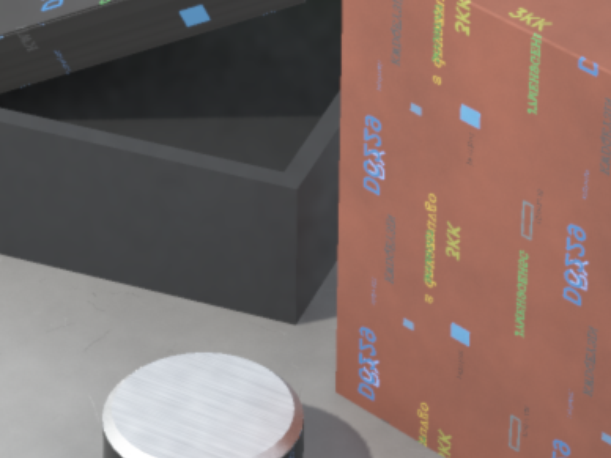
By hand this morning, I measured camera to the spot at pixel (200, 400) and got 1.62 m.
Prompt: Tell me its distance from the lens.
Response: 1.62 m.

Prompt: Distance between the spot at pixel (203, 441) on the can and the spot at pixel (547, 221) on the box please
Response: I get 0.19 m.

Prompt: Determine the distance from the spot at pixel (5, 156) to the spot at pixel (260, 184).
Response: 0.14 m

